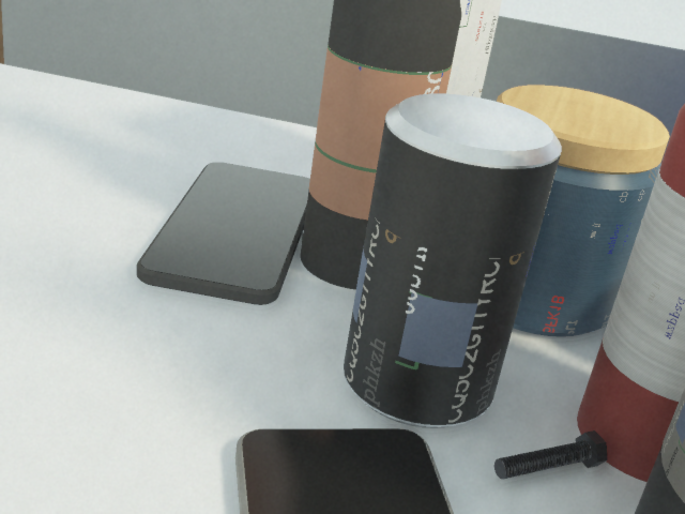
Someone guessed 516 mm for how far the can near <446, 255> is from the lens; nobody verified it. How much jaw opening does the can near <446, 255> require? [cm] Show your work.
Distance from the camera: about 33.7 cm
Opposite edges: (363, 247), (526, 275)
Apparent size = sqrt((526 - 363)^2 + (275 - 247)^2) = 165 px
Focal length: about 870 px
Actual size = distance from the camera * apparent size / focal length = 33.7 * 165 / 870 = 6.4 cm
